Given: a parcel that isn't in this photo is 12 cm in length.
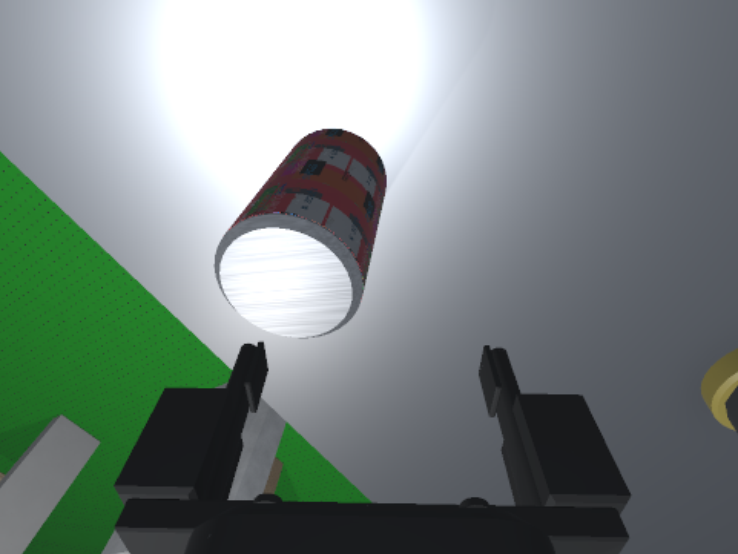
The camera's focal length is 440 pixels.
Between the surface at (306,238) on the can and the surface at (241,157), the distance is 14.3 cm.
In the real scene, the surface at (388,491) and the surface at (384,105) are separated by 41.8 cm, point to point.
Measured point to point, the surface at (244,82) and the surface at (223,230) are 10.8 cm apart.
